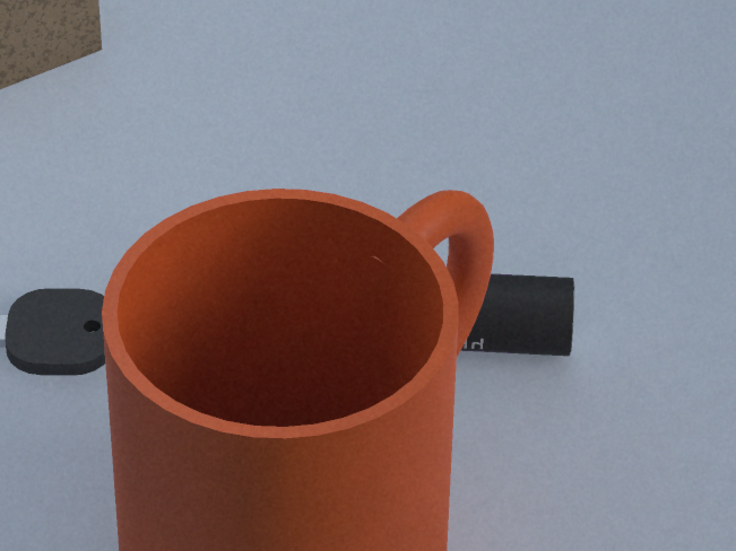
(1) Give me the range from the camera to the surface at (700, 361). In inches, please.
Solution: ~25.7in
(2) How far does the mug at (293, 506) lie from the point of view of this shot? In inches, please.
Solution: ~21.3in
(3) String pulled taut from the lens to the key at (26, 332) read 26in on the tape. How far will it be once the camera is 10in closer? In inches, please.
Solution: 16in
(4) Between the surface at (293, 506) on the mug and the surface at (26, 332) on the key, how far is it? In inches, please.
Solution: ~5.2in
